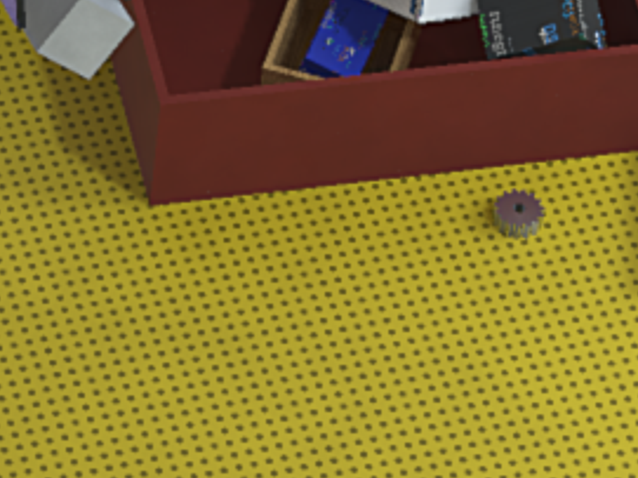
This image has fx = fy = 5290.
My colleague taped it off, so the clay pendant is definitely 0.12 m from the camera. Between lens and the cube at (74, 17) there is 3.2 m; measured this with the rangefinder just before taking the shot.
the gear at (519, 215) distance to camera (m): 3.4
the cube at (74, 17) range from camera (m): 3.2
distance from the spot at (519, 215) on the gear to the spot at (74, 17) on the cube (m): 0.4
